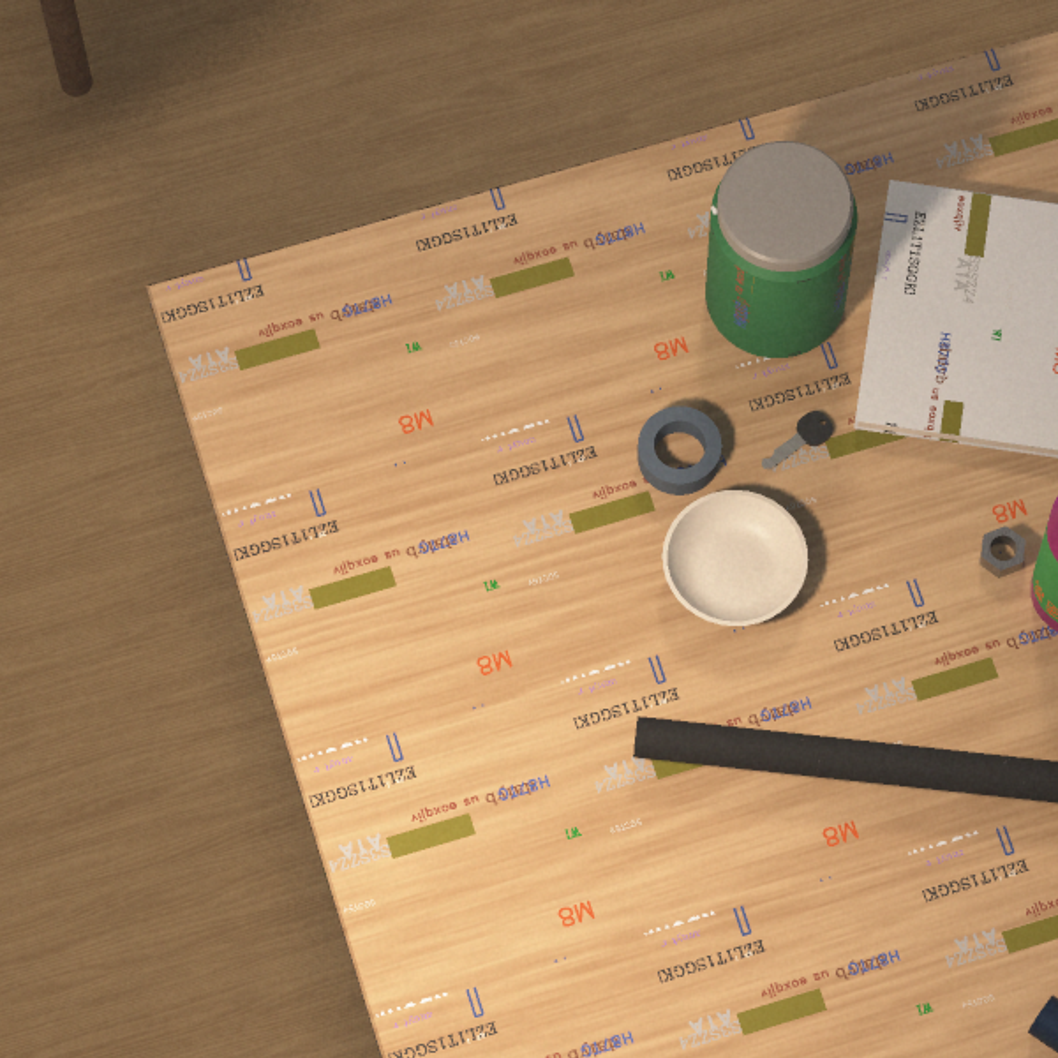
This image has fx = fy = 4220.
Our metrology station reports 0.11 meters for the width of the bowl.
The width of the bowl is 0.11 meters.
